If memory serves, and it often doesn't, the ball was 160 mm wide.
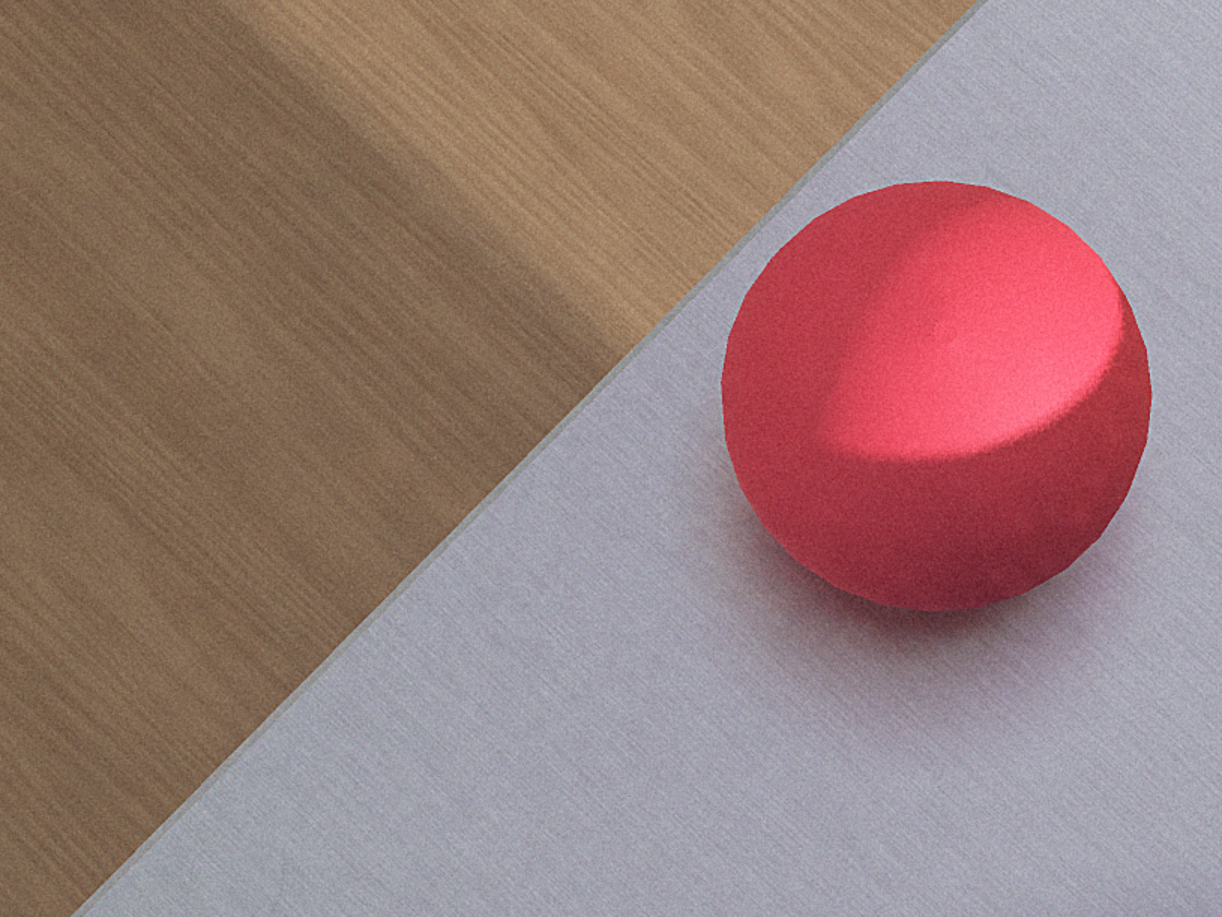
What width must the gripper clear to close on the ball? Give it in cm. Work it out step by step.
Distance ≈ 46.9 cm
Opposite edges: (784, 245), (1087, 548)
Size in the image = √((1087 − 784)² + (548 − 245)²) = 429 px
Focal length ≈ 2970 px
Physical size = distance × size in the image ÷ focal length = 46.9 × 429 ÷ 2970 = 6.8 cm
